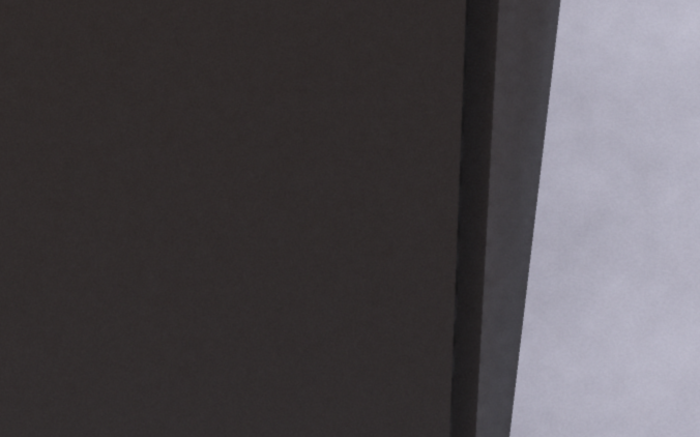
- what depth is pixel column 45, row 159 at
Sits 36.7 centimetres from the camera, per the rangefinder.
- 36.7 centimetres
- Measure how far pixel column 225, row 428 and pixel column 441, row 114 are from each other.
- 9.4 centimetres
